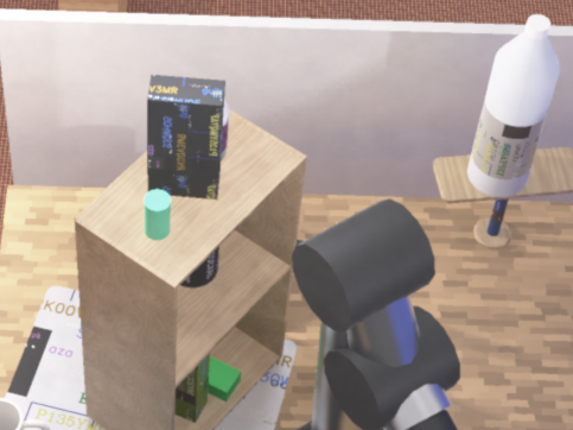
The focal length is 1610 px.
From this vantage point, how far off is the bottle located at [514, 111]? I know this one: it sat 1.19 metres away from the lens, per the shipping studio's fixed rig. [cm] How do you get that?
Depth: about 119.0 cm, as given
Answer: 119.0 cm
